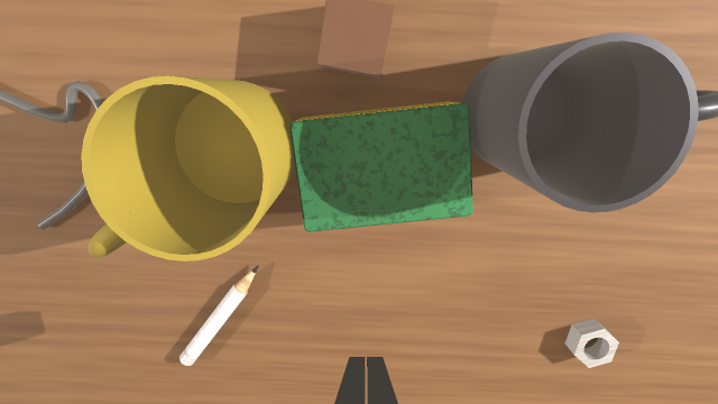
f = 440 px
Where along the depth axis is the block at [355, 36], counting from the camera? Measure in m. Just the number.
0.217
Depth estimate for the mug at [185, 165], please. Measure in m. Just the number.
0.263
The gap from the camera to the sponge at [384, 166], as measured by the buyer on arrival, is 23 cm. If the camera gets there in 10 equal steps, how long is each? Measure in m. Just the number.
0.023
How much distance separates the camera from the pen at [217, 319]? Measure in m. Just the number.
0.284
